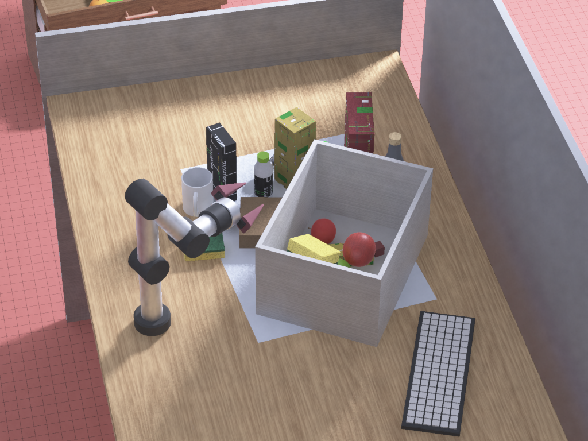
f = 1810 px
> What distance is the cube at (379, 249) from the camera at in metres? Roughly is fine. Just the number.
4.4
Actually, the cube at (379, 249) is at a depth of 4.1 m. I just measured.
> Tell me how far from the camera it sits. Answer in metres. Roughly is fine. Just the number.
4.1
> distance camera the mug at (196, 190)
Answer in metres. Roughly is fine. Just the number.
4.2
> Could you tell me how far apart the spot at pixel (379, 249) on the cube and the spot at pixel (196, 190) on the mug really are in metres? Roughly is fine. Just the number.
0.4
